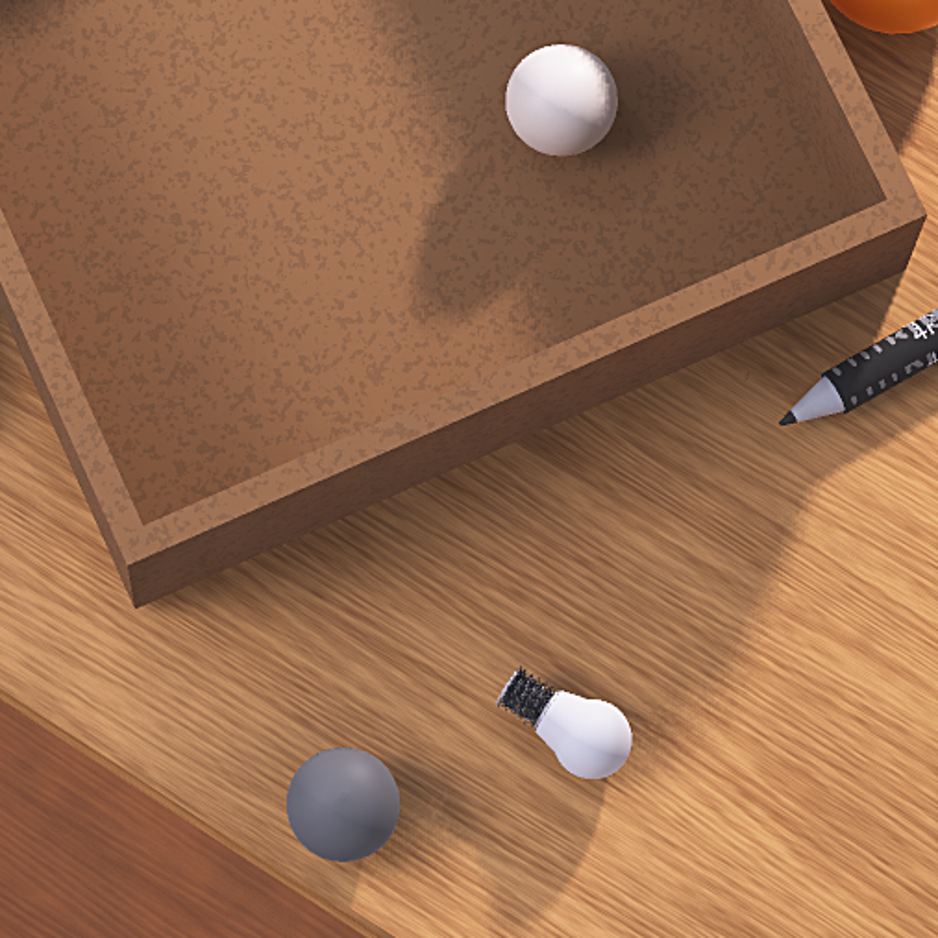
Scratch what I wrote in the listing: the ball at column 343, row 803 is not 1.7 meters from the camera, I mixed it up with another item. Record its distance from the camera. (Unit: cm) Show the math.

Physical size: about 3.8 cm
Edge pixels: (287, 804), (398, 804)
Size in the image = 398 - 287 = 111 px
Focal length: about 5410 px
Depth = focal length * physical size / size in the image = 5410 * 3.8 / 111 = 185.2 cm
